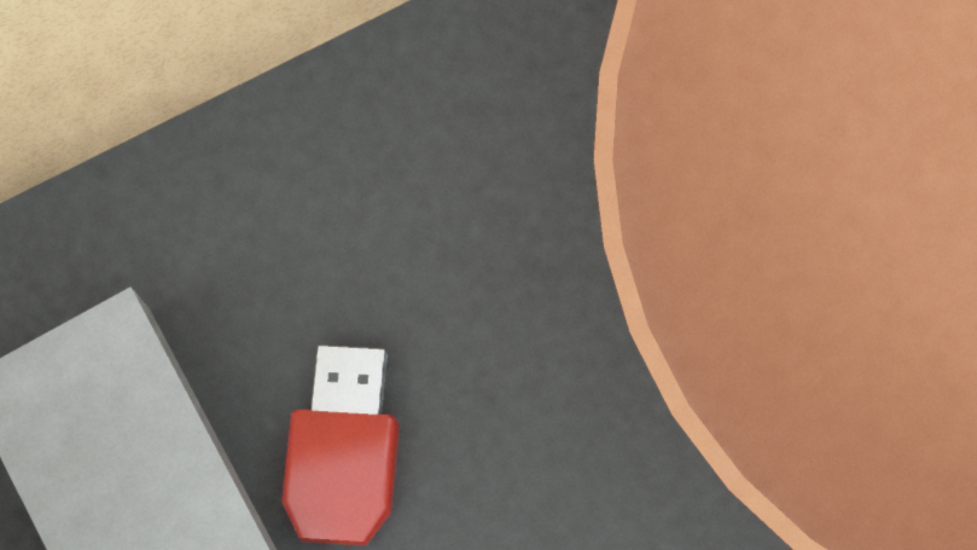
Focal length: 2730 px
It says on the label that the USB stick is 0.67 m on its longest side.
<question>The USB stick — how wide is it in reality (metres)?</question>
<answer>0.019 m</answer>
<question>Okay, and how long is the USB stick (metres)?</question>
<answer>That 0.67 m doesn't fit this picture. I'd estimate 0.034 m.</answer>
